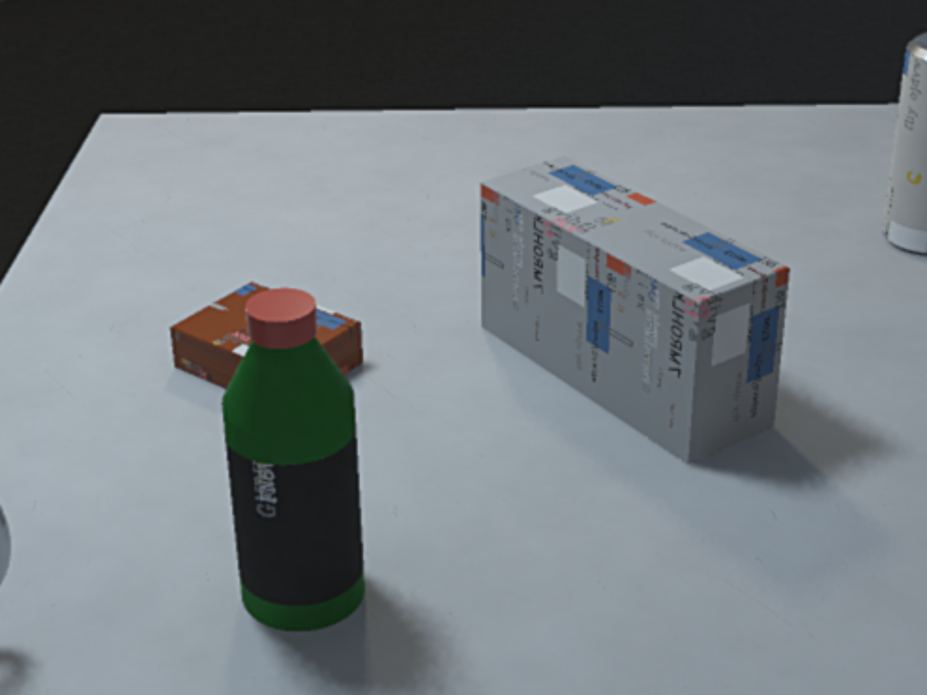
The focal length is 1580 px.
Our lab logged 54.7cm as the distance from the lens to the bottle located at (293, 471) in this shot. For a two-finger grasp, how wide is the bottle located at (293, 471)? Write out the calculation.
Distance from the camera: about 54.7 cm (from the question)
Opposite edges: (227, 463), (356, 455)
Apparent size = sqrt((356 - 227)^2 + (463 - 455)^2) = 129 px
Actual size = distance from the camera * apparent size / focal length = 54.7 * 129 / 1580 = 4.5 cm
